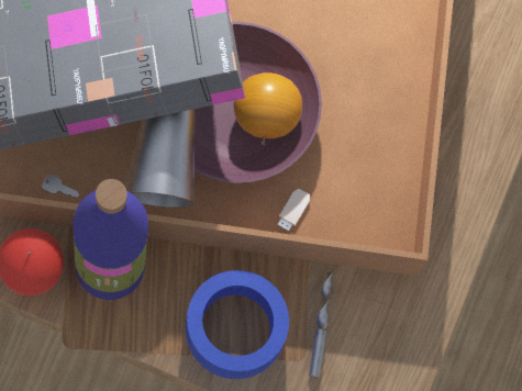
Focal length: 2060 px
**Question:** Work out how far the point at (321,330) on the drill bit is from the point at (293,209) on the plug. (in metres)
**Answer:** About 0.14 metres

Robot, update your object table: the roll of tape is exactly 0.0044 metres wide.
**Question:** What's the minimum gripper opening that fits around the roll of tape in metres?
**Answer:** Roughly 0.11 metres. The 0.0044 metres figure must have the wrong number or unit.

